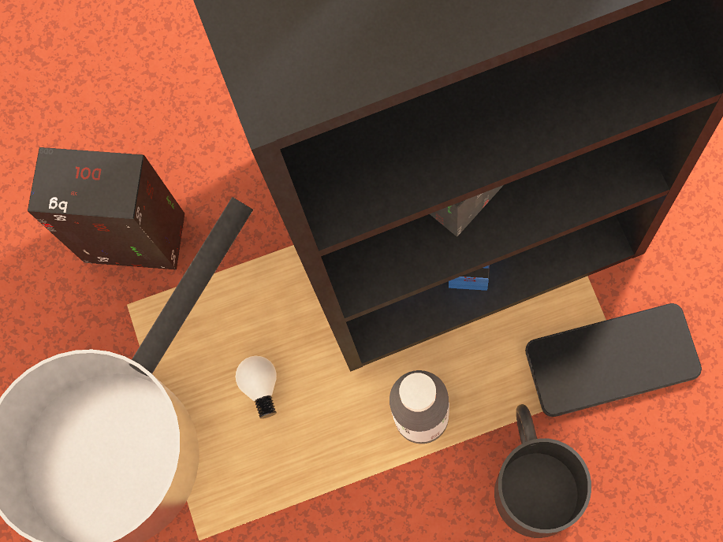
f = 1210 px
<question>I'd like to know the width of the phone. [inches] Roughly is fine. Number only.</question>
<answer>3</answer>
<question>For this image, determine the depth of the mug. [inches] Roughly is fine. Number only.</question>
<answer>44</answer>
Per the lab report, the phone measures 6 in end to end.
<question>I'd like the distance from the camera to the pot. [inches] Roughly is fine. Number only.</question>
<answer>44</answer>
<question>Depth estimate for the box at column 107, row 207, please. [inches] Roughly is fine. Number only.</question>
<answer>40</answer>
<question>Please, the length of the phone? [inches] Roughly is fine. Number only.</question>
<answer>6</answer>
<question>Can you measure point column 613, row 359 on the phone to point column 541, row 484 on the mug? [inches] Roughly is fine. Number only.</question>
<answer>5</answer>
